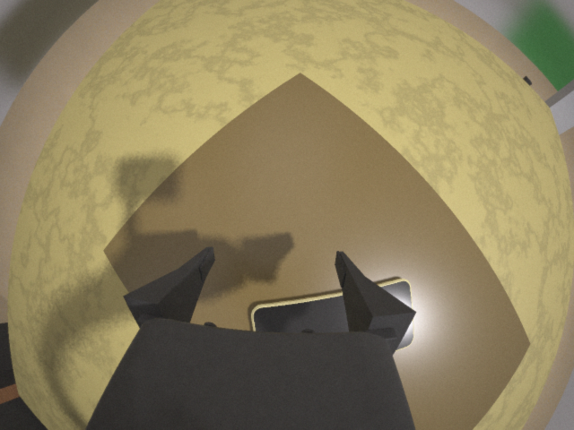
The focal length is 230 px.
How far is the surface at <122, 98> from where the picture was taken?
Roughly 221 mm
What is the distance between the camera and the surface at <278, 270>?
Roughly 186 mm
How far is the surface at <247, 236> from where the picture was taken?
Roughly 190 mm
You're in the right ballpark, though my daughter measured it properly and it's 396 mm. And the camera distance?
396 mm
